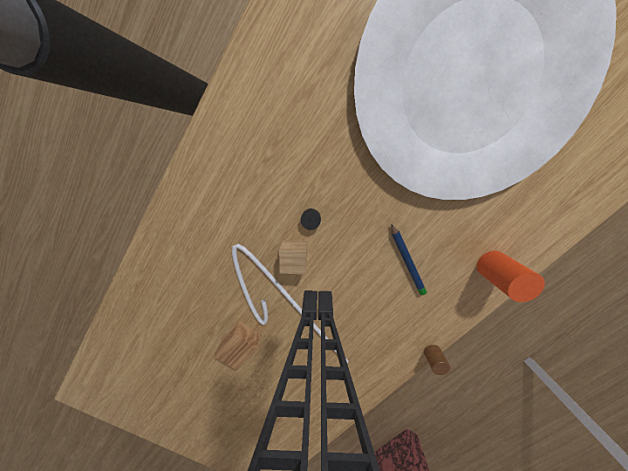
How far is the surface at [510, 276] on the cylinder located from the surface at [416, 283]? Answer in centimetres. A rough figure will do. 11 cm
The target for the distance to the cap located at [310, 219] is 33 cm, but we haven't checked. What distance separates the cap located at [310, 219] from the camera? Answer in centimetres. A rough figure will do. 31 cm
